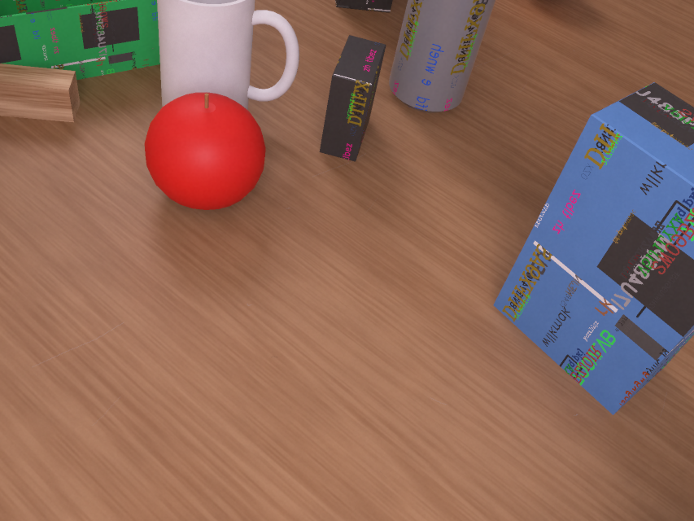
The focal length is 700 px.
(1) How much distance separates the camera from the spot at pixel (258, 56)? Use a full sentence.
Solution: The distance from the camera to the spot at pixel (258, 56) is 64.2 cm.
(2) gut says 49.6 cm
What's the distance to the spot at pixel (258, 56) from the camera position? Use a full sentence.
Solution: The camera is separated from the spot at pixel (258, 56) by 64.2 cm.
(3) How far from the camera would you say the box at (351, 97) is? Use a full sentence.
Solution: The box at (351, 97) is at a depth of 52.1 cm.
